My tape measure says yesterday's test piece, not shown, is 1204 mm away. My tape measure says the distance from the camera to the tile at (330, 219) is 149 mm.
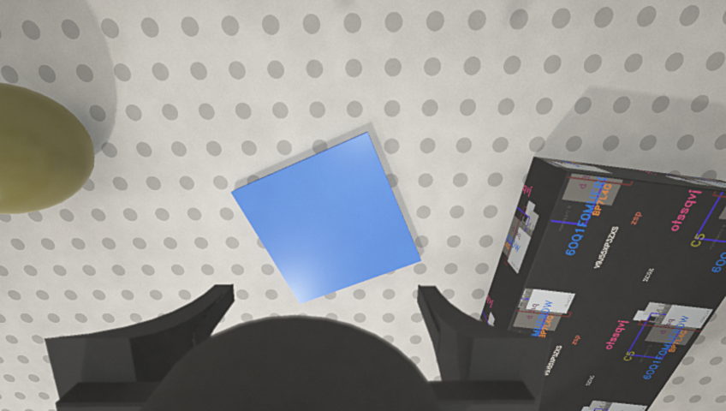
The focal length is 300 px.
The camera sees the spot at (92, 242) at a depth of 161 mm.
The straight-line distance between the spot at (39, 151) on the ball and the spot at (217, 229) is 70 mm.
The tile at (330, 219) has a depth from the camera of 149 mm.
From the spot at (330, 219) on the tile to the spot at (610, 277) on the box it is 127 mm.
